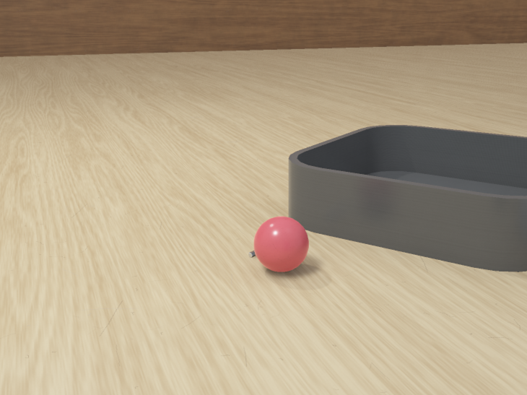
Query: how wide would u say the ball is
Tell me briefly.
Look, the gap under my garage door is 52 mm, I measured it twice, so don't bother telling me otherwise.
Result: Maybe 38 mm.
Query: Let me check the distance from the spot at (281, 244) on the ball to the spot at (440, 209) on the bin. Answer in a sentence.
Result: That's roughly 123 mm.
